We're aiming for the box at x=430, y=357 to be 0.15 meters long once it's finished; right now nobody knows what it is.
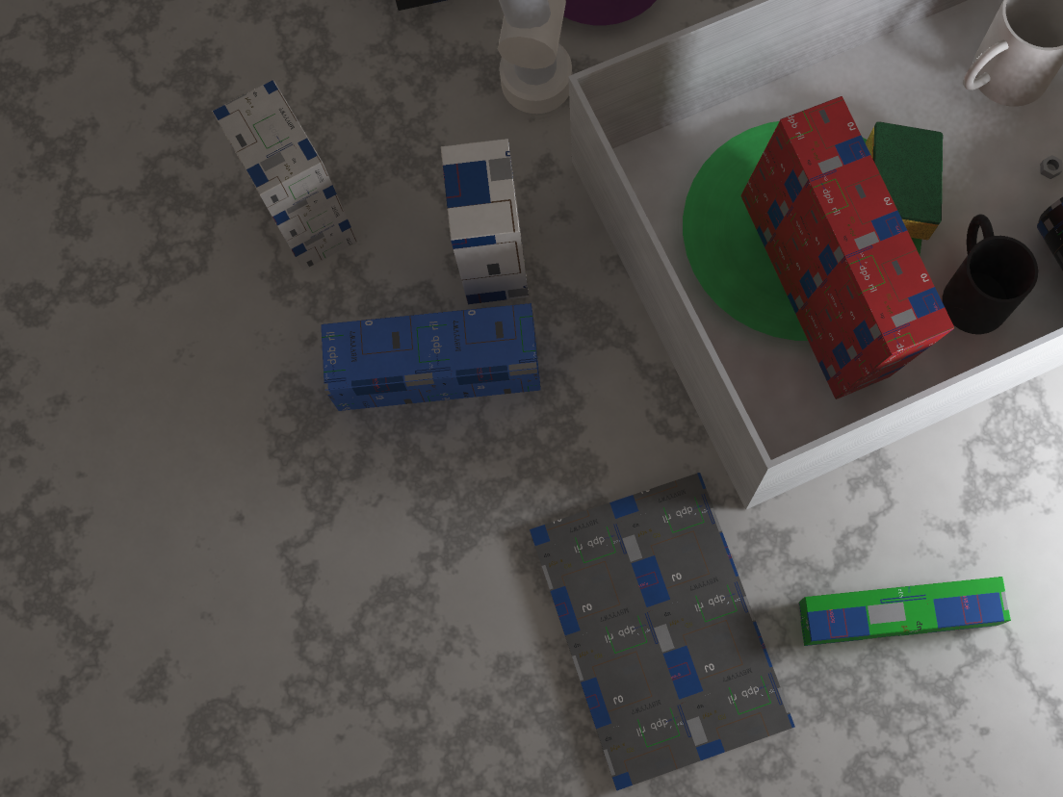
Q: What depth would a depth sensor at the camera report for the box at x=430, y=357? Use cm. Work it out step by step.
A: True size ≈ 19.7 cm
Edge pixels: (323, 368), (536, 346)
Size in pixels = √((536 - 323)² + (368 - 346)²) = 214 px
Focal length ≈ 1320 px
Distance = focal length × true size / size in pixels = 1320 × 19.7 / 214 = 121.5 cm
